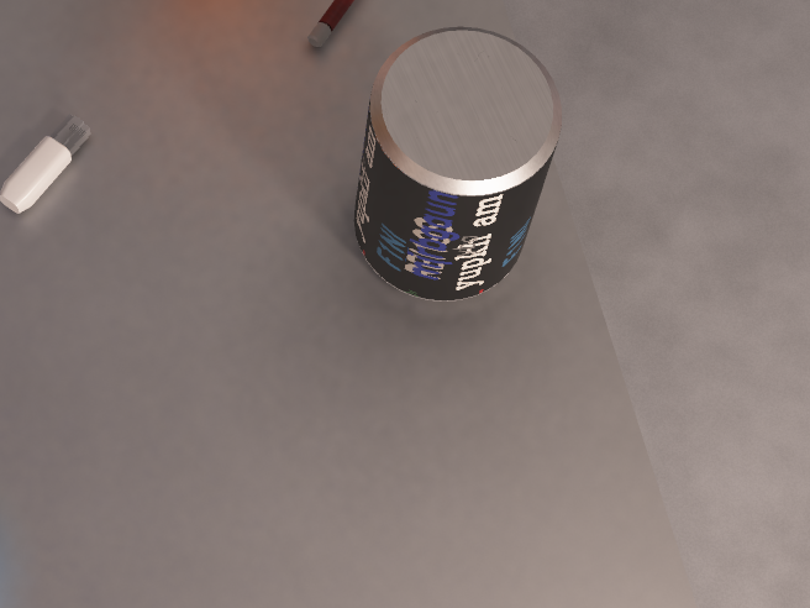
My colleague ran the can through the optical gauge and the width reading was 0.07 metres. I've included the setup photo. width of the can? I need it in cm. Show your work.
Actual size ~ 7.0 cm (your figure)
Answer: 7.0 cm
